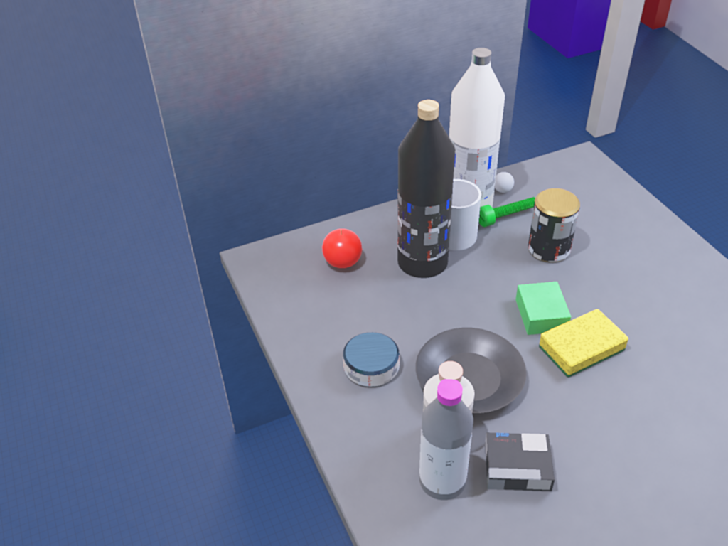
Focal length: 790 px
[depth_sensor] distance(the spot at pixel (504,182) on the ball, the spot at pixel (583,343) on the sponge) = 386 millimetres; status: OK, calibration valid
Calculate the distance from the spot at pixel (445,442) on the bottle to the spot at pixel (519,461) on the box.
145 millimetres
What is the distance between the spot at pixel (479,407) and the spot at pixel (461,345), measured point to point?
119 millimetres
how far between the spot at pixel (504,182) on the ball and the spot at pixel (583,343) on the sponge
386 millimetres
